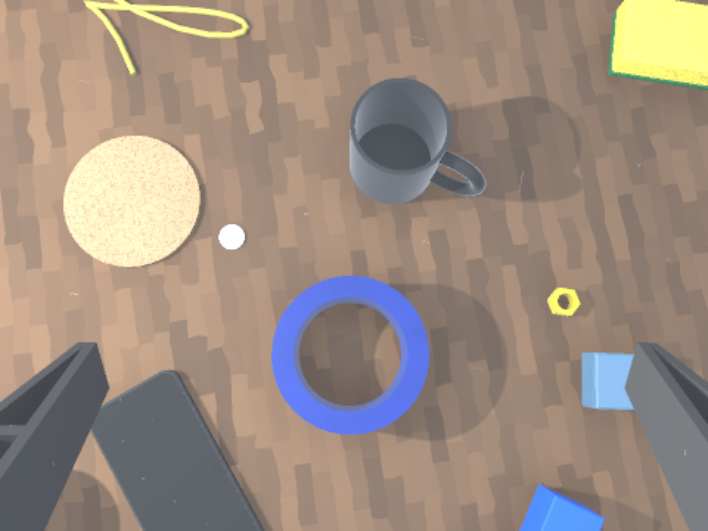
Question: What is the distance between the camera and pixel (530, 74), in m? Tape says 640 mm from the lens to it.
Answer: 0.64

